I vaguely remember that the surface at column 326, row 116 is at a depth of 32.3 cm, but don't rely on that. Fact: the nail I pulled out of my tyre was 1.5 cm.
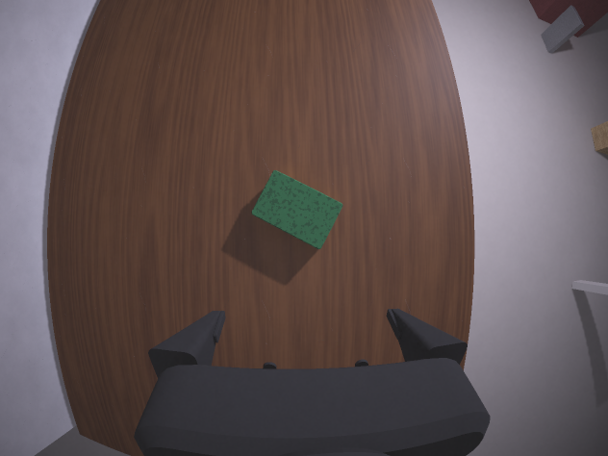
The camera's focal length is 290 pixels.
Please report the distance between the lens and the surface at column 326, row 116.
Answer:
36.8 cm
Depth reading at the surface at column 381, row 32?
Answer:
37.1 cm
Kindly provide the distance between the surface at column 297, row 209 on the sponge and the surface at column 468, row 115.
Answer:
136.4 cm
